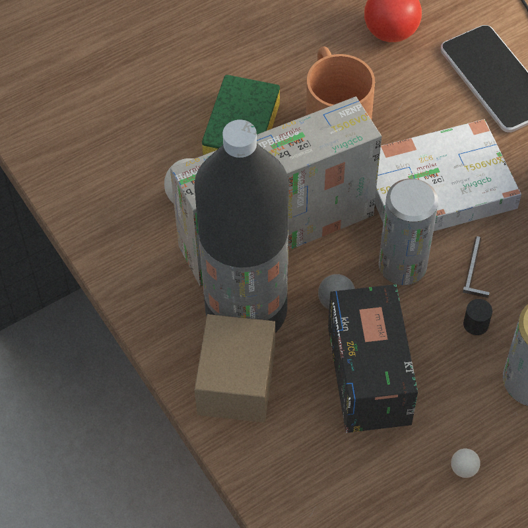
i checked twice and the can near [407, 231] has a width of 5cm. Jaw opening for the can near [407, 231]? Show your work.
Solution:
Actual size ≈ 5.0 cm, as given
Answer: 5.0 cm
